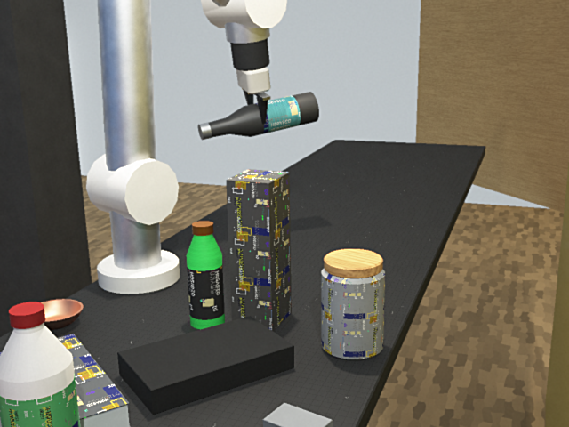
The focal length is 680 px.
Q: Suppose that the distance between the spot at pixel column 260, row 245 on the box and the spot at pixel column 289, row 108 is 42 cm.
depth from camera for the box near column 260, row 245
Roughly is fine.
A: It's 90 cm away.
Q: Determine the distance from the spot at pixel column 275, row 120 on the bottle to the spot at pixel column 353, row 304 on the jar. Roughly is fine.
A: I get 51 cm.
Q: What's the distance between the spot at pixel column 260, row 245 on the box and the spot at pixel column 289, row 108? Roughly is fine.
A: I'll go with the given 42 cm.
